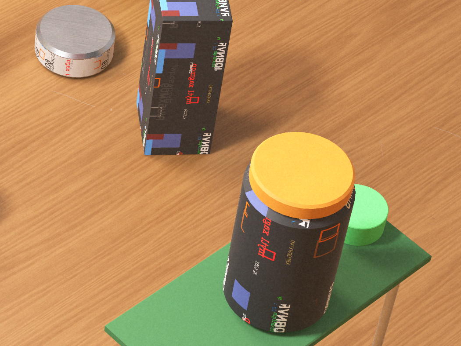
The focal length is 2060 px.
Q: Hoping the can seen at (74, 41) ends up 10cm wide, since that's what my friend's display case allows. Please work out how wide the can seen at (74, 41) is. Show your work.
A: Distance ≈ 219.2 cm
Edges: (35, 36), (114, 45)
Span in the image = √((114 - 35)² + (45 - 36)²) = 80 px
Actual span = distance · span in the image / focal length = 219.2 · 80 / 2060 = 8.5 cm
